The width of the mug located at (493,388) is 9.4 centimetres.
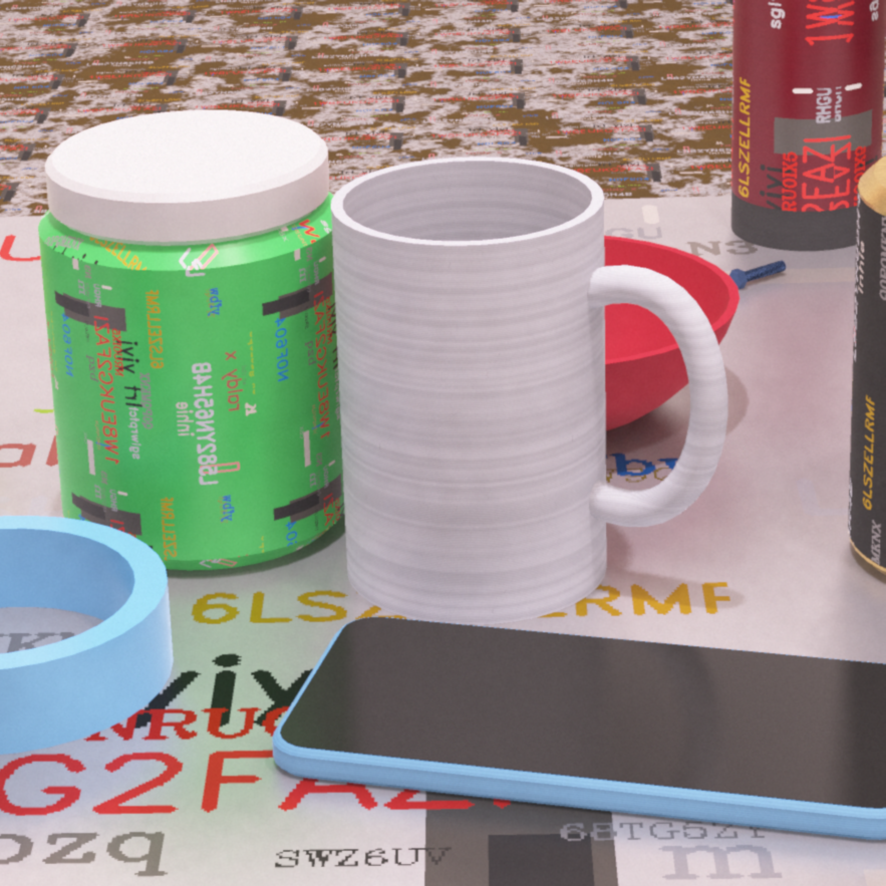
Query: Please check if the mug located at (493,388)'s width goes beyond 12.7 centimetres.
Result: No.
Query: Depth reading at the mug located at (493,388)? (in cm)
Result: Around 71 centimetres.
